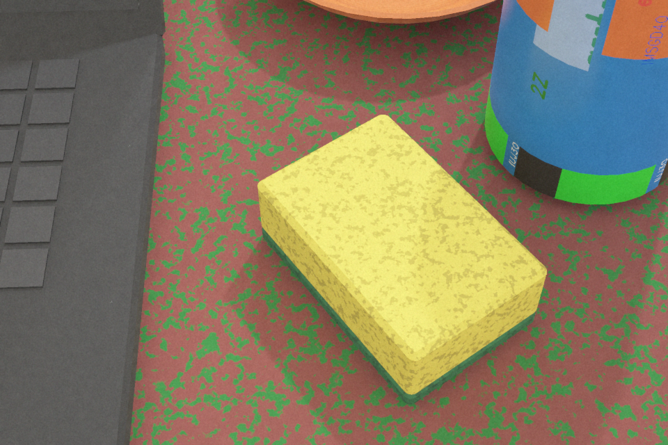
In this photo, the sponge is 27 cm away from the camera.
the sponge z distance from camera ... 27 cm
